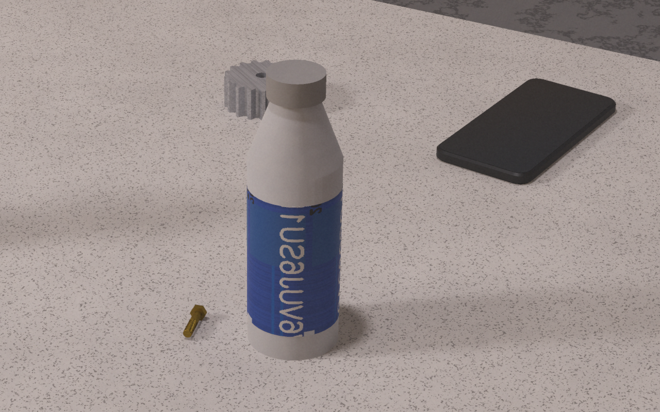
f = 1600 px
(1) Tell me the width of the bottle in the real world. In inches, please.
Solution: 1.9
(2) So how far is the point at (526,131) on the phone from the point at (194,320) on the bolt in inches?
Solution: 12.3
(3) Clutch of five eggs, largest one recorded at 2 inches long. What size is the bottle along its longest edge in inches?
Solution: 6.3
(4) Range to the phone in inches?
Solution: 42.4
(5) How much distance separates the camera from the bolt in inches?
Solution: 34.2
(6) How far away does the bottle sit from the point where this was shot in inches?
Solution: 31.7
